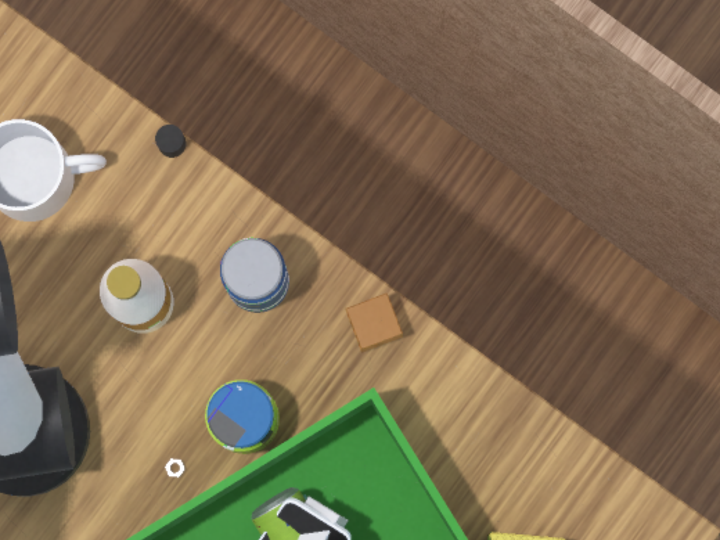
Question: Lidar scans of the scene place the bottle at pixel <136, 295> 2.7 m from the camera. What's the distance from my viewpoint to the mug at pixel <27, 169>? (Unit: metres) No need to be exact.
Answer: 2.9 m

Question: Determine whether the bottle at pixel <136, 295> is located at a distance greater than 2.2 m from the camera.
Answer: yes

